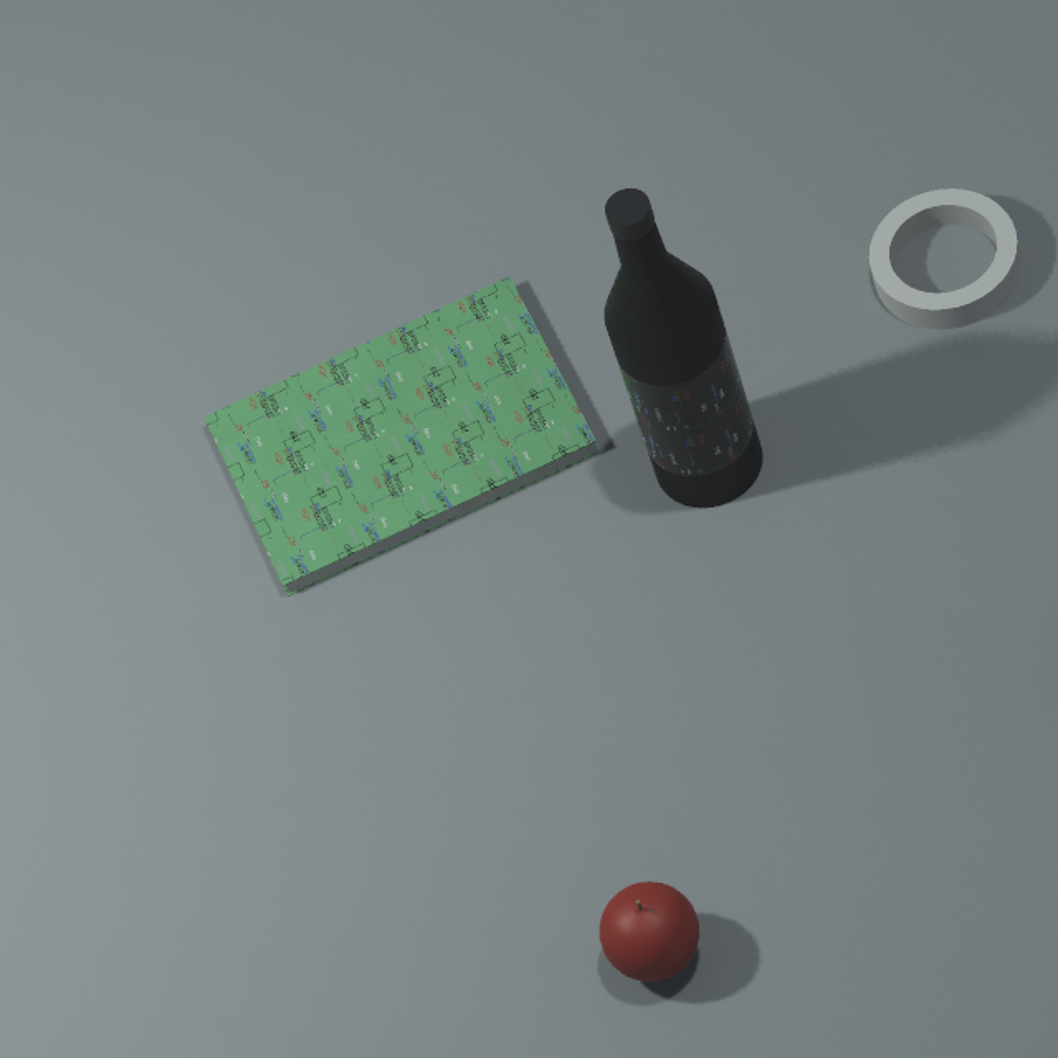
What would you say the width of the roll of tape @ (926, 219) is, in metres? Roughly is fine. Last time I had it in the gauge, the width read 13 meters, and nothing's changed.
Roughly 0.1 meters. The 13 meters figure must have the wrong number or unit.

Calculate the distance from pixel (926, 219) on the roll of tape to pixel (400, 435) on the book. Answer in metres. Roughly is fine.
~0.4 meters

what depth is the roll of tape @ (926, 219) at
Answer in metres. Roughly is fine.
~3.8 meters

